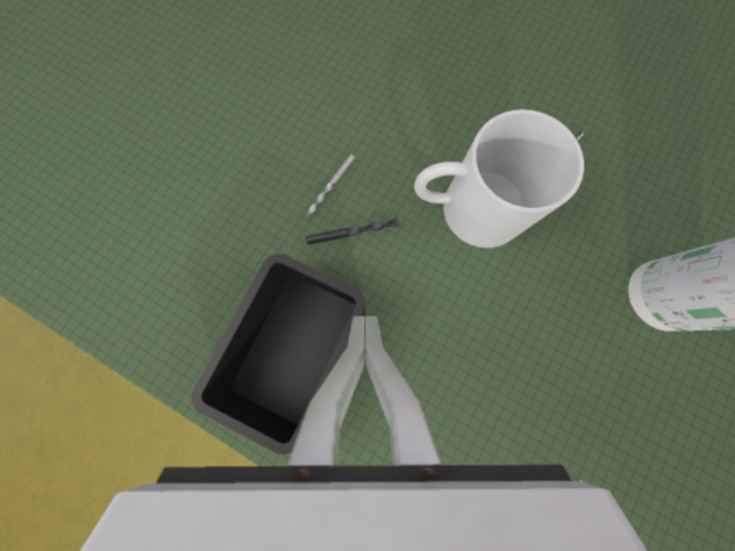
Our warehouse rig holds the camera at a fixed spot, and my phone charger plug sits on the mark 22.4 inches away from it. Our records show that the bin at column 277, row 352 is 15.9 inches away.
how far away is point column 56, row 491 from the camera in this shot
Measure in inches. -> 53.2 inches
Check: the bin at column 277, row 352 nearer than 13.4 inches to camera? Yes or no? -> no
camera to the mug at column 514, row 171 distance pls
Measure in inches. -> 16.8 inches
